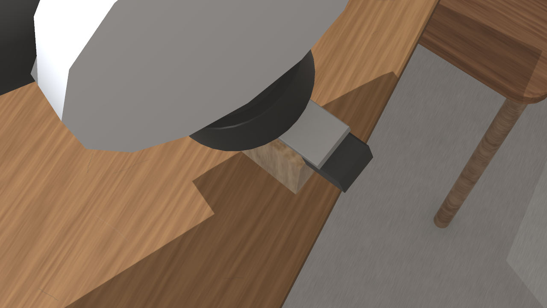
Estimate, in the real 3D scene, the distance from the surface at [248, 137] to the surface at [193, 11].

5.8 inches

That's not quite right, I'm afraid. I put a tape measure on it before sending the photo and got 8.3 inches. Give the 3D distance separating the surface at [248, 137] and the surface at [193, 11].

8.3 inches

